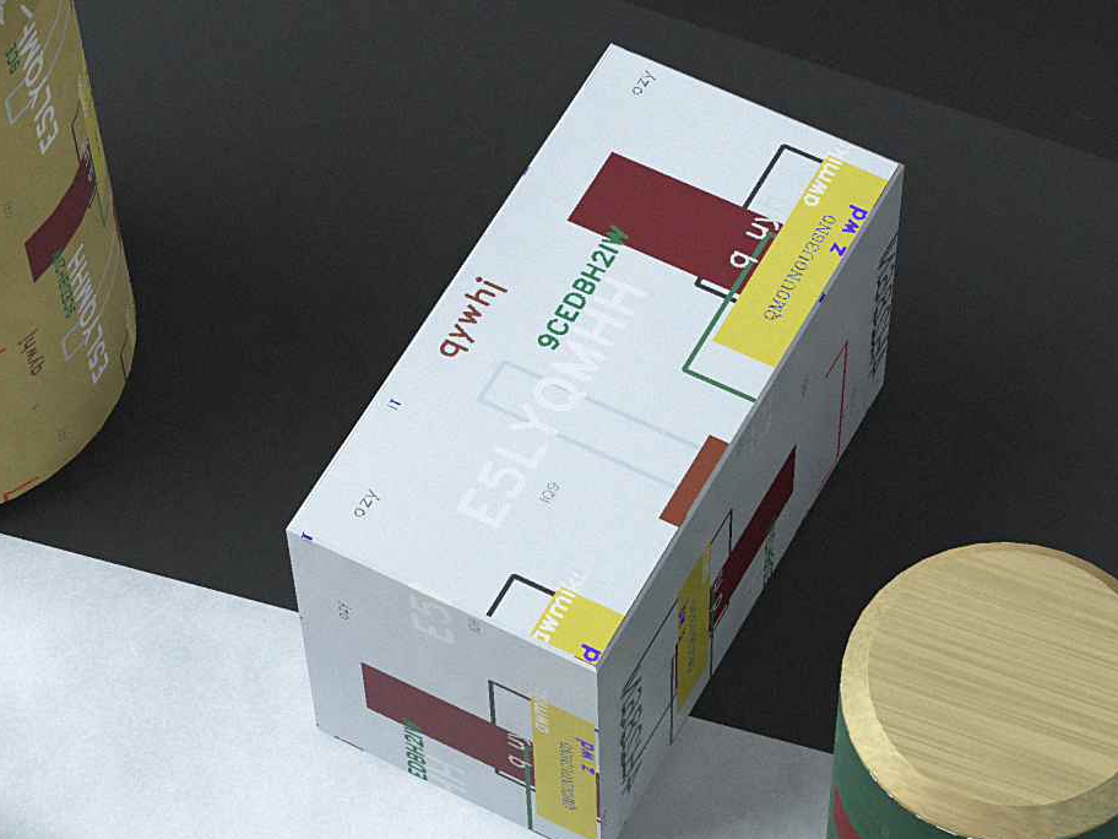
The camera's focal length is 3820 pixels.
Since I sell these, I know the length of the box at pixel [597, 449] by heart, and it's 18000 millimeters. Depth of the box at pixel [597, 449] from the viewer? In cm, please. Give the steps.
18000 millimeters can't be right, so I'll go by the picture.
Real span ≈ 14.3 cm
Endpoints: (401, 768), (784, 115)
Apparent span = √((784 - 401)² + (768 - 115)²) = 757 px
Depth = focal length · real span / apparent span = 3820 · 14.3 / 757 = 72.2 cm
